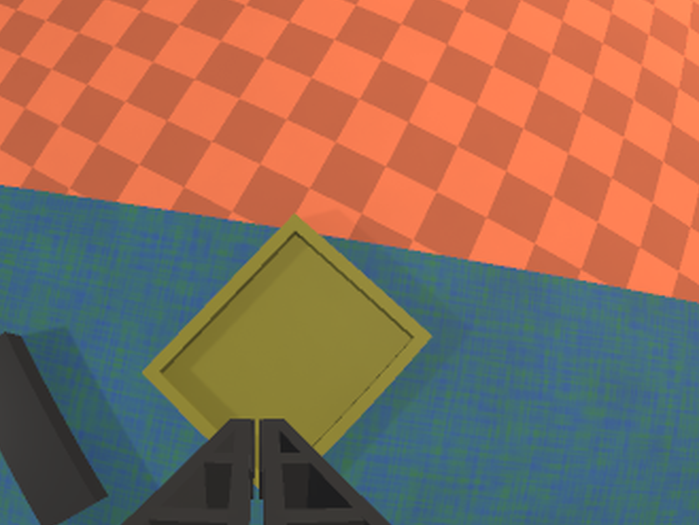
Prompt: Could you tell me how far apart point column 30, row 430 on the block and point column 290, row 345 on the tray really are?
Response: 13.8 centimeters

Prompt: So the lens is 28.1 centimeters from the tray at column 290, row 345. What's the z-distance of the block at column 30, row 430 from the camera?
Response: 24.8 centimeters

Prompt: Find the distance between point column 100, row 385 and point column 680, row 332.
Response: 32 centimeters

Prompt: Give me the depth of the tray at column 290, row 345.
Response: 28.1 centimeters

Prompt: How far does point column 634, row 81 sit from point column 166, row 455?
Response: 35.3 centimeters

